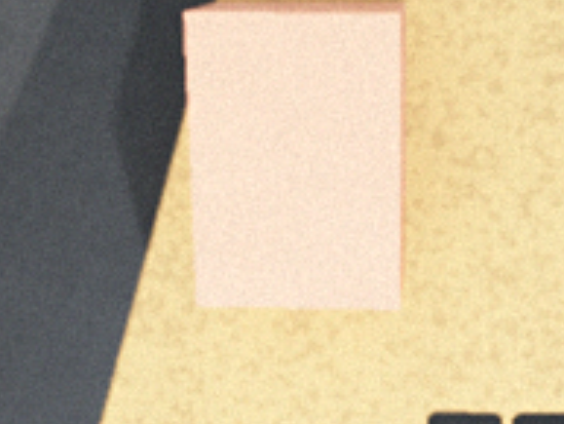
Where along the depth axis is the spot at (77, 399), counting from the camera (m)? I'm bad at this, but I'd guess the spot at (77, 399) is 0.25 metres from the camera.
0.288 meters.
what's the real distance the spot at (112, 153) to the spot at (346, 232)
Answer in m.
0.105 meters.
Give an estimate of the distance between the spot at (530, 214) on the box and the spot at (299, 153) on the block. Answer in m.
0.051 meters.
